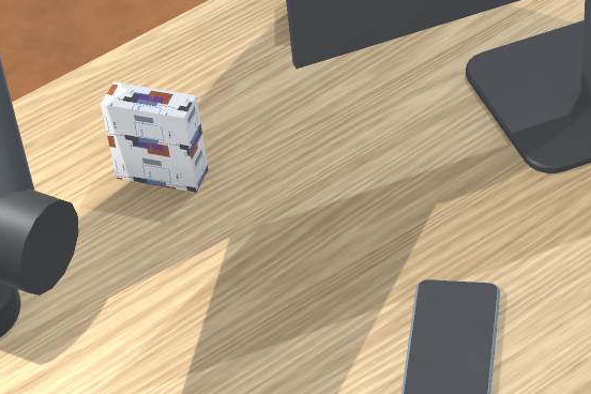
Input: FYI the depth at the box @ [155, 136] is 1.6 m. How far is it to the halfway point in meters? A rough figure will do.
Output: 0.8 m
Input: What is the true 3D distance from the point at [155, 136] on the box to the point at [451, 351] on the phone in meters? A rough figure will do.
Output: 0.3 m
